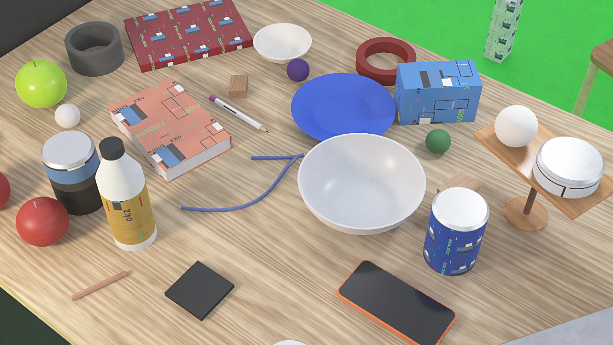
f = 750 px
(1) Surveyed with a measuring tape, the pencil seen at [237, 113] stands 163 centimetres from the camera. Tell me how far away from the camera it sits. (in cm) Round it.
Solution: 163 centimetres
